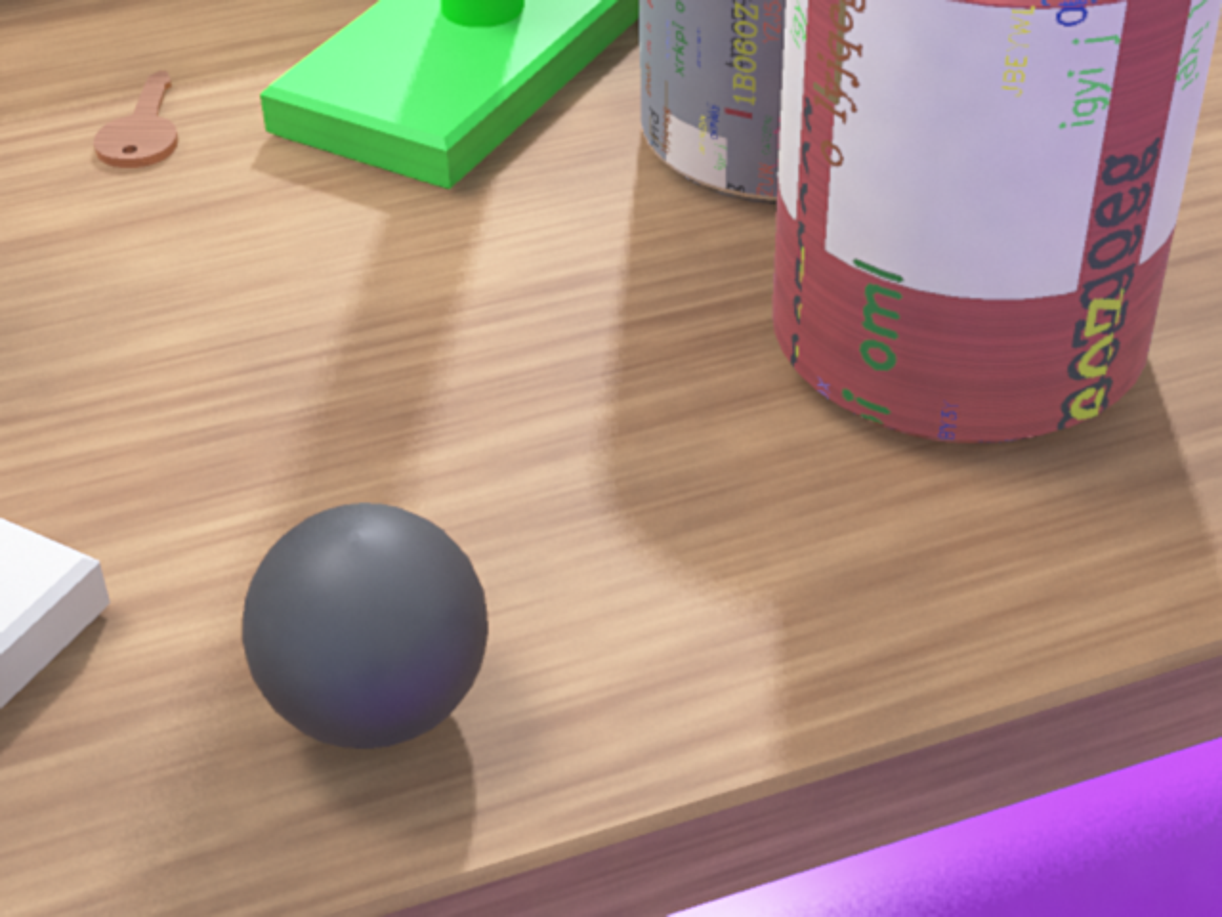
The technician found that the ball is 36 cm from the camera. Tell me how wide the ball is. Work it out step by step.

Distance = 36.0 cm (your figure)
Endpoints: (243, 625), (487, 625)
Apparent span = 487 − 243 = 244 px
Focal length ≈ 1940 px
Actual span = distance × apparent span ÷ focal length = 36.0 × 244 ÷ 1940 = 4.5 cm
